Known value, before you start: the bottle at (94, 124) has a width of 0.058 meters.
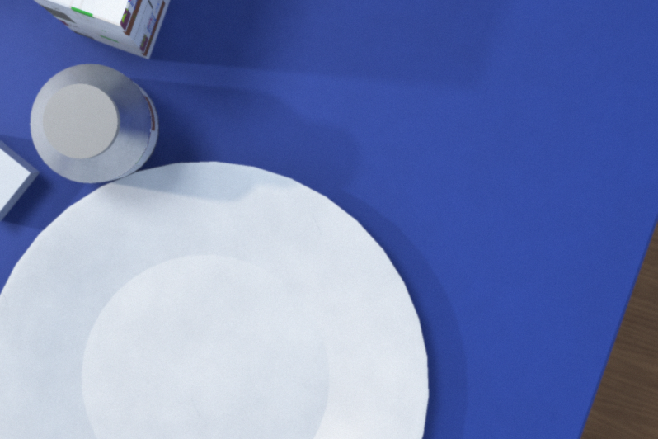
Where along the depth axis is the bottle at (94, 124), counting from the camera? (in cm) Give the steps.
Real size = 5.8 cm (given)
Endpoints: (48, 80), (137, 169)
Size in pixels = sqrt((137 - 48)**2 + (169 - 80)**2) = 126 px
Focal length ~ 1310 px
Distance from the camera = focal length * real size / size in pixels = 1310 * 5.8 / 126 = 60.3 cm
